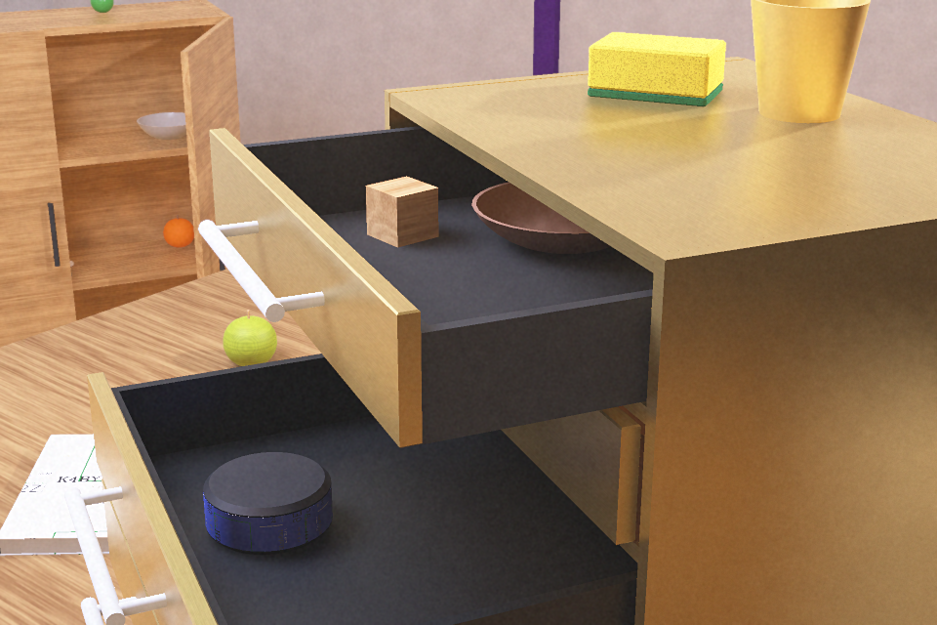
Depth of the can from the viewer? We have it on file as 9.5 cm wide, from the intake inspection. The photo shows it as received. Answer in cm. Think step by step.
True size = 9.5 cm (from the question)
Edges: (204, 506), (331, 500)
Apparent size = sqrt((331 - 204)^2 + (506 - 500)^2) = 127 px
Focal length: about 1400 px
Distance from the camera = focal length * true size / apparent size = 1400 * 9.5 / 127 = 104.7 cm
